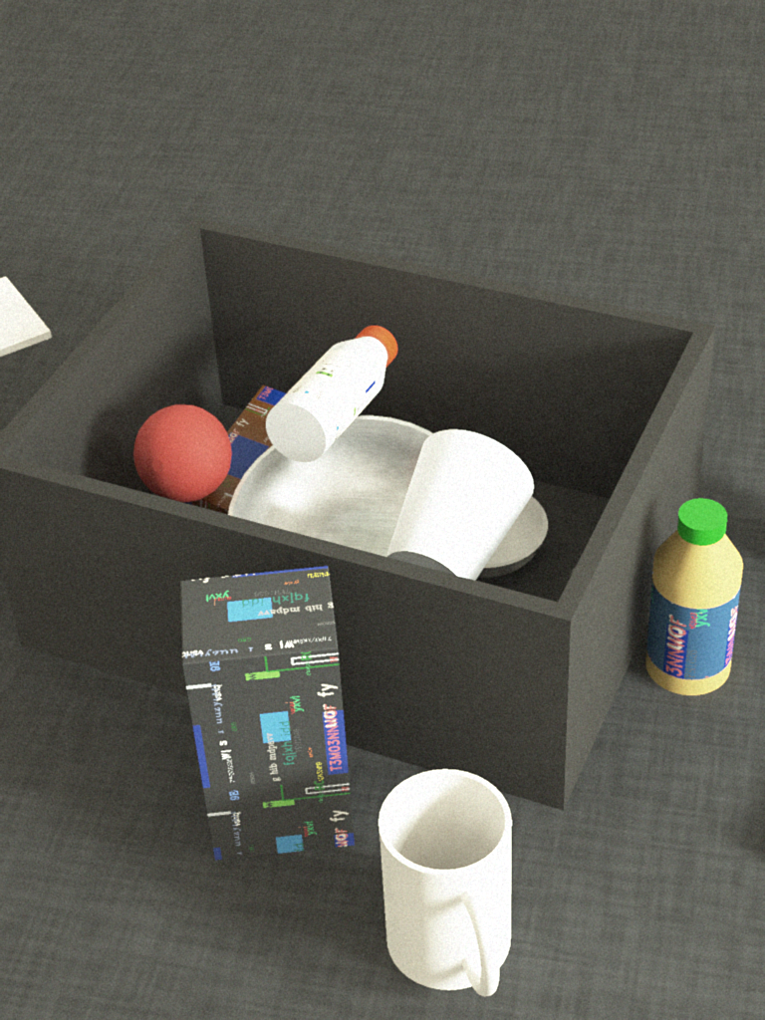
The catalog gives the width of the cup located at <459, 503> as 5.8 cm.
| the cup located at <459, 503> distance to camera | 95 cm |
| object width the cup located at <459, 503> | 5.8 cm |
